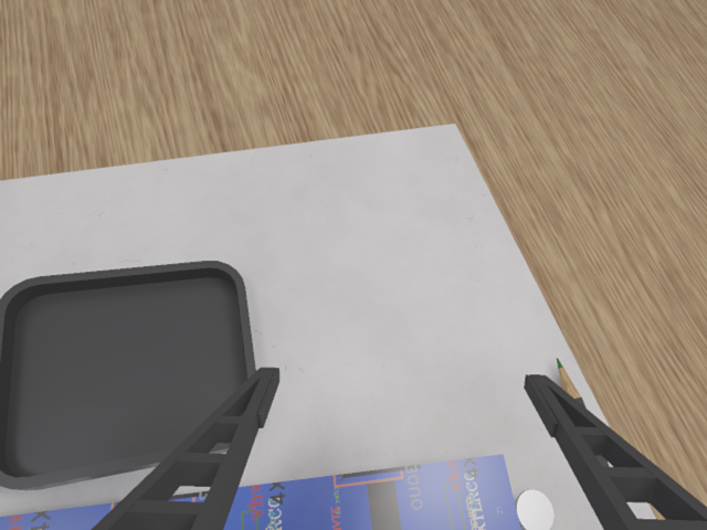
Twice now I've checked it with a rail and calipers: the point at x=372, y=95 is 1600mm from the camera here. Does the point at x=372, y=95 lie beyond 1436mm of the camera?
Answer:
Yes.
